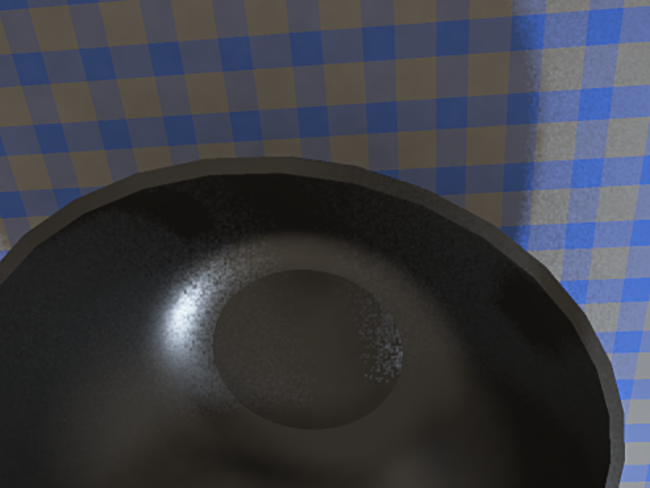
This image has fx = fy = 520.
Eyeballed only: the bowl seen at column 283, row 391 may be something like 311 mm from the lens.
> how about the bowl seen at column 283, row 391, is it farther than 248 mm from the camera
no
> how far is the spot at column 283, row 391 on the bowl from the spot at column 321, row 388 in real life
About 13 mm.
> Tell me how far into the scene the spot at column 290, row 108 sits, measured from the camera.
About 142 mm from the camera.
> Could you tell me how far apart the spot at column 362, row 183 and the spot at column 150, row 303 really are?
They're about 90 mm apart.
